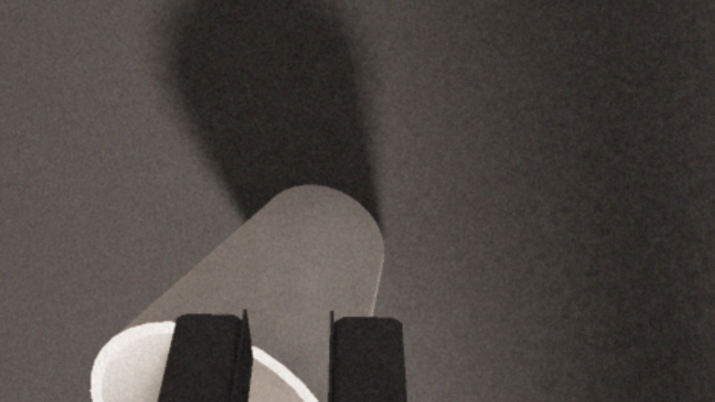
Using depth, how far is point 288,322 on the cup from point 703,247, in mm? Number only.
129
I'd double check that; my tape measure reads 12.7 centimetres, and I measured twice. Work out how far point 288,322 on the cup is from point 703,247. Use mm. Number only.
127
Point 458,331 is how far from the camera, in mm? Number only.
241
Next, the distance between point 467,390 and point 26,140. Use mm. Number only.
190
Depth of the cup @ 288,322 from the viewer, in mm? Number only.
157
